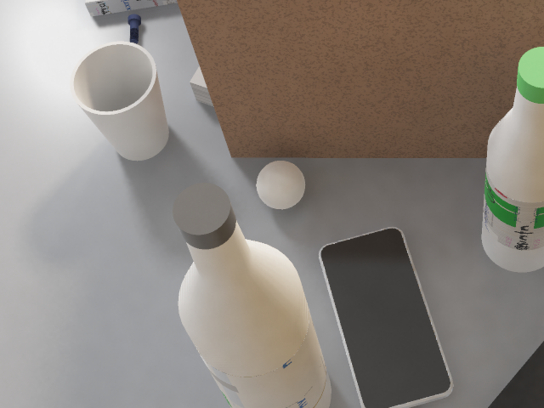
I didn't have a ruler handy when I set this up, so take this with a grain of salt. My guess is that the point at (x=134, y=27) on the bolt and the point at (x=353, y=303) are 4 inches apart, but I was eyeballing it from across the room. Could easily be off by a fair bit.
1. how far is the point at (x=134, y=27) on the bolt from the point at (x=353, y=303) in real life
13.5 inches.
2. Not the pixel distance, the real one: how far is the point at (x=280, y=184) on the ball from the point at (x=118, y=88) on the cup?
6.9 inches.
